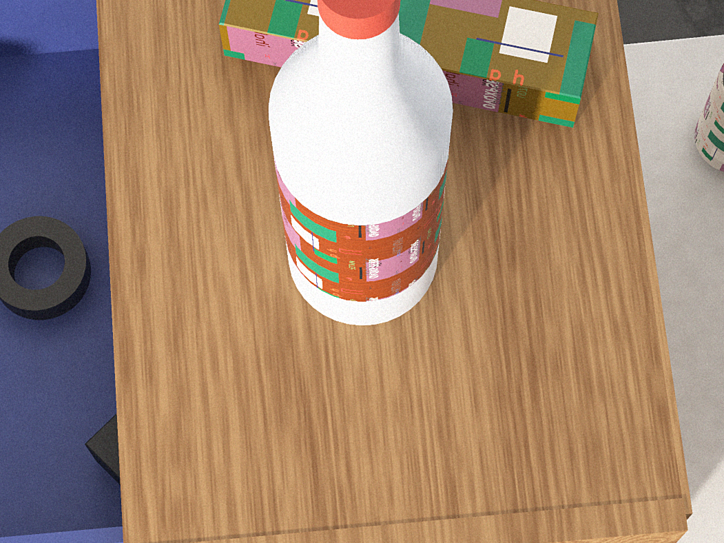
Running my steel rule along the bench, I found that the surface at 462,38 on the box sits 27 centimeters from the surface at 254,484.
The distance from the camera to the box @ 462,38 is 101.6 centimeters.
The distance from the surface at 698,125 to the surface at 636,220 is 59.5 centimeters.
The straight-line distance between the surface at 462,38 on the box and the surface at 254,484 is 27 centimeters.
